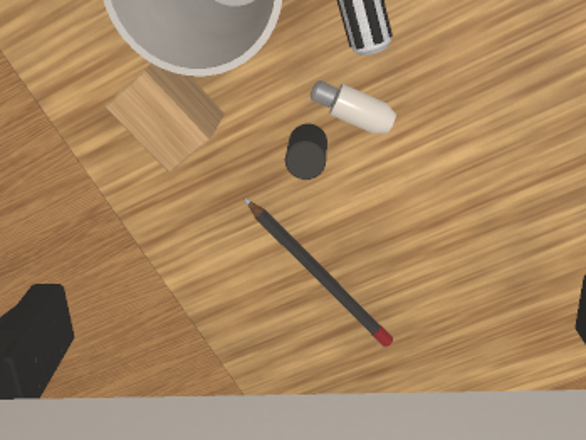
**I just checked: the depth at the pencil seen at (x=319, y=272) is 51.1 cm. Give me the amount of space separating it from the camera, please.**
51.1 cm

